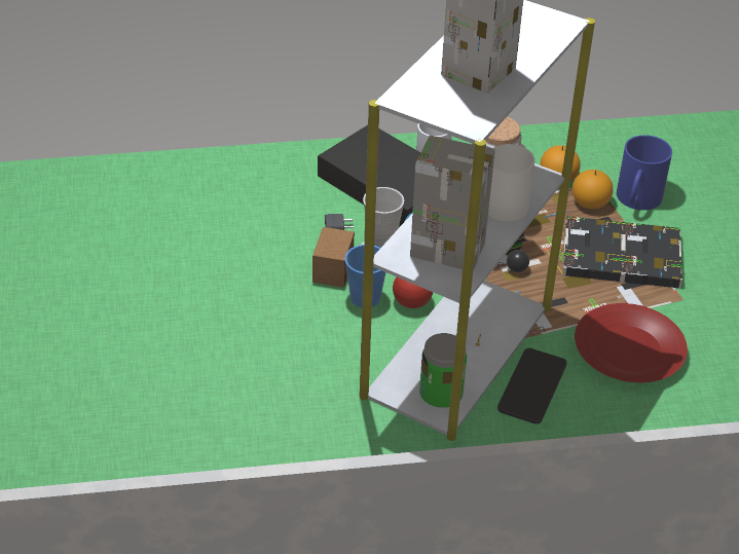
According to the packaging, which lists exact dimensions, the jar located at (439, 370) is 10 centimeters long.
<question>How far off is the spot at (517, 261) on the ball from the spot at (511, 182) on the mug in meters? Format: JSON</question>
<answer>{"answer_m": 0.33}</answer>
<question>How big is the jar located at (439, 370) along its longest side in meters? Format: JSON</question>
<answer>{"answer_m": 0.1}</answer>
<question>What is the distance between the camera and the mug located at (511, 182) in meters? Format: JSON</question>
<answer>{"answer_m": 1.78}</answer>
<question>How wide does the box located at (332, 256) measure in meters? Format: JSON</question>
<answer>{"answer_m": 0.05}</answer>
